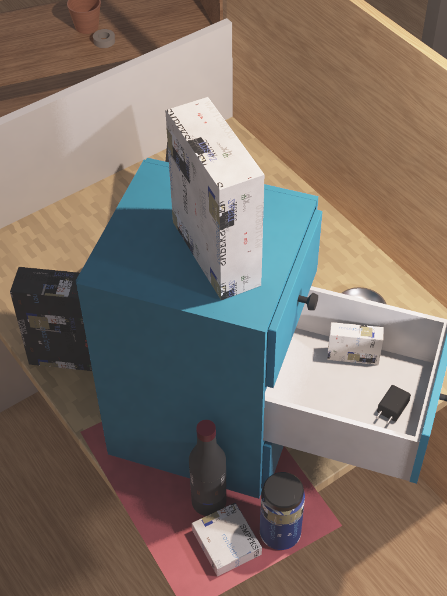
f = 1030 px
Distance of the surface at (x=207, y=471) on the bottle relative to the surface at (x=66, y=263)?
around 0.66 meters
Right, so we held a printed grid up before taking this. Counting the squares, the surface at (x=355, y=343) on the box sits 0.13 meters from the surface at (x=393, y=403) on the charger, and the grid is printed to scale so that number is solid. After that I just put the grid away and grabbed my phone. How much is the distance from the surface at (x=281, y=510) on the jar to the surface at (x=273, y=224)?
around 0.49 meters
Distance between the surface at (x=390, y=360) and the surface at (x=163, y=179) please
around 0.55 meters
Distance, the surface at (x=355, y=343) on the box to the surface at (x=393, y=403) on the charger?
0.13 meters
